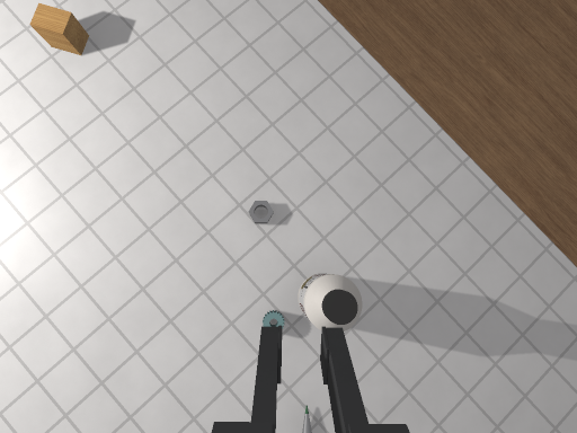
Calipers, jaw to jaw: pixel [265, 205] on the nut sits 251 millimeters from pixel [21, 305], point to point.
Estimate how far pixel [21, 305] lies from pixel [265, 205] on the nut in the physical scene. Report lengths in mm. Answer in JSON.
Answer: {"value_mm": 251}
